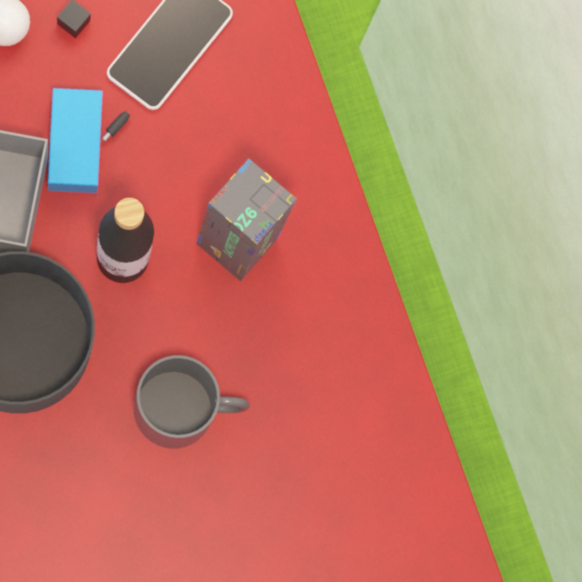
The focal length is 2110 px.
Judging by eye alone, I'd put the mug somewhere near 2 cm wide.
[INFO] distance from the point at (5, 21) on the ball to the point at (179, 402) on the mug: 48 cm.
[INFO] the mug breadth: 10 cm.
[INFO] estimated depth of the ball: 241 cm.
